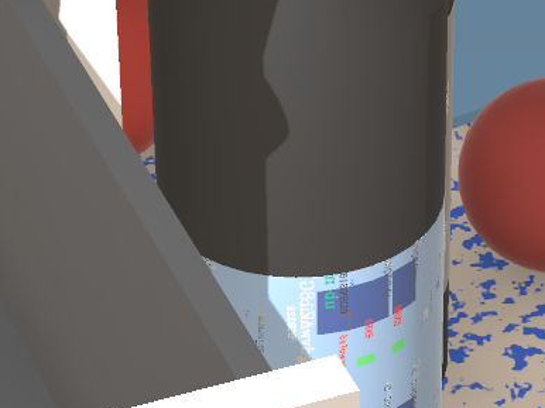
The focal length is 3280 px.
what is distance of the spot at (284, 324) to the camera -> 97.7 cm
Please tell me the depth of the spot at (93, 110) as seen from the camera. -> 78.3 cm
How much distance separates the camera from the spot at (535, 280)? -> 121.8 cm
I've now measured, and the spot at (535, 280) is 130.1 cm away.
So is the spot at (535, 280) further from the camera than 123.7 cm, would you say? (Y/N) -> Y
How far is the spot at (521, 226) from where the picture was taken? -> 126.6 cm
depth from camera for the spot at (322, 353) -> 105.1 cm
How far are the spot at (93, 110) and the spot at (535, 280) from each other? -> 49.1 cm
